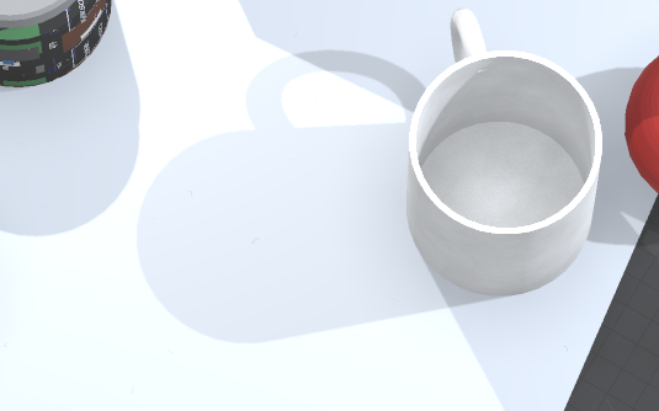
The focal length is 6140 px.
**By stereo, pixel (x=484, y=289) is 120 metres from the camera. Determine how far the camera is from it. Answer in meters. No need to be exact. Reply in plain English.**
About 2.9 metres, going by the photo. Is 120 metres a typo?

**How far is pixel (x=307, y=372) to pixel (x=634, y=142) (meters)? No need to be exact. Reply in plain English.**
approx 0.2 metres

